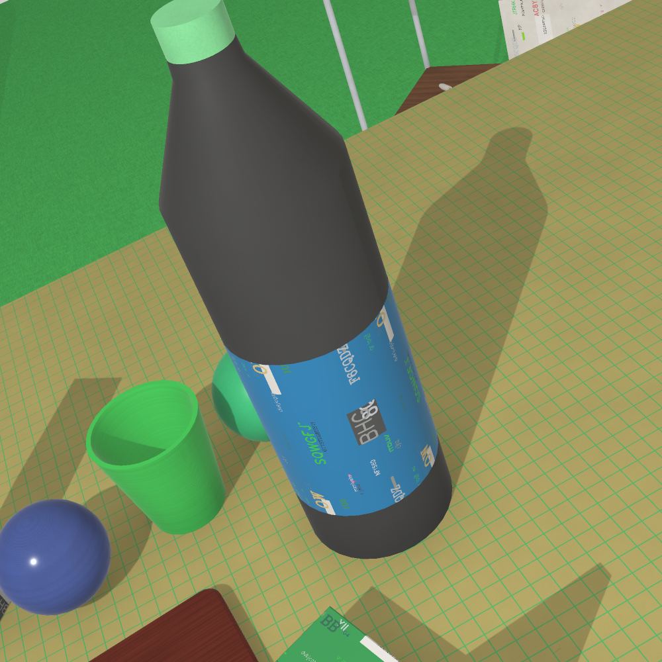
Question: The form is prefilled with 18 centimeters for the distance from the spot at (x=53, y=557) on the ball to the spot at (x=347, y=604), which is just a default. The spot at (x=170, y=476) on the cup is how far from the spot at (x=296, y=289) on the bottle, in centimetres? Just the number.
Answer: 18.7

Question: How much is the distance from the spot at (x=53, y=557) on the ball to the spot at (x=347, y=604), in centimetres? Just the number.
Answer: 16.6

